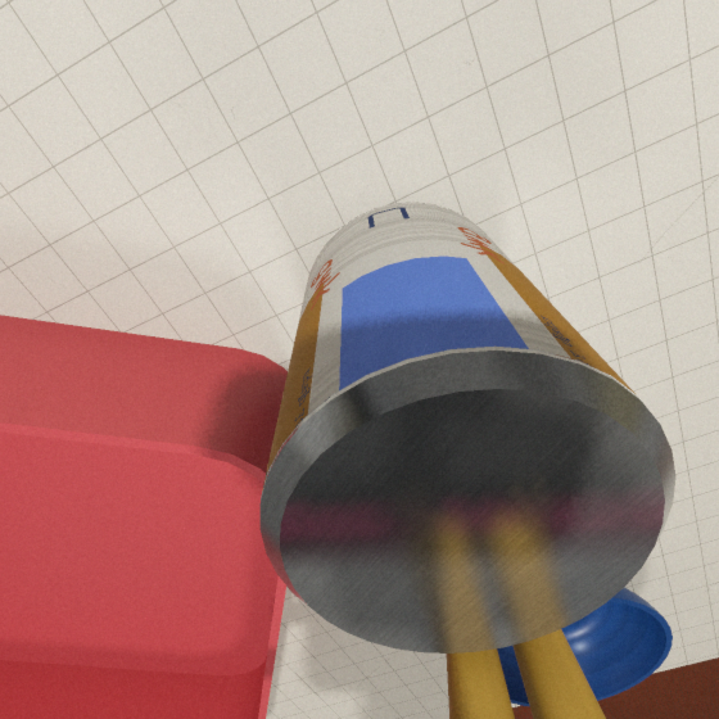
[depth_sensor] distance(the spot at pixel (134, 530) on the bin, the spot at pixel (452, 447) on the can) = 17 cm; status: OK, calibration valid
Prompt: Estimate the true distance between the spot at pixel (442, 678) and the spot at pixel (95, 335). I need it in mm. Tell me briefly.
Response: 234 mm

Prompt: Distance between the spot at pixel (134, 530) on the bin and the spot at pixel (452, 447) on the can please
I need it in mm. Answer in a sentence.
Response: I get 170 mm.

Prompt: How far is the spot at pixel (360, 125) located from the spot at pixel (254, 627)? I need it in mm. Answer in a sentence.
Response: It comes to 210 mm.

